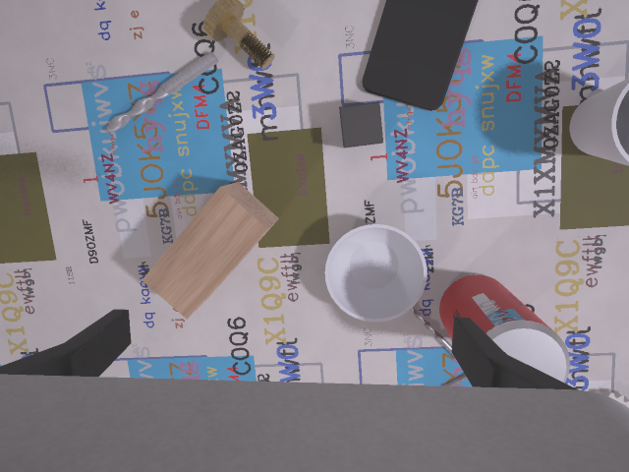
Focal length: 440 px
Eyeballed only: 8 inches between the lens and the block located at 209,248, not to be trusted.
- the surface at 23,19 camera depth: 16 inches
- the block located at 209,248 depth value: 15 inches
